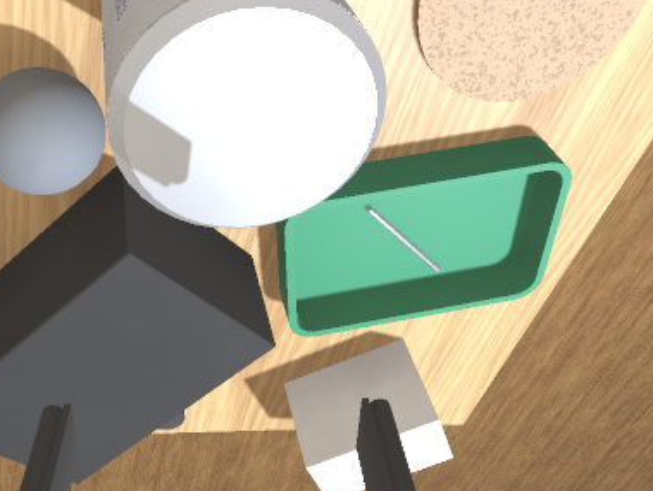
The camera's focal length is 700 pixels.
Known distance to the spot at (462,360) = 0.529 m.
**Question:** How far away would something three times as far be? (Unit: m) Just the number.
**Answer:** 1.587

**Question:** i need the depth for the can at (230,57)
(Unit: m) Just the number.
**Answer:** 0.181

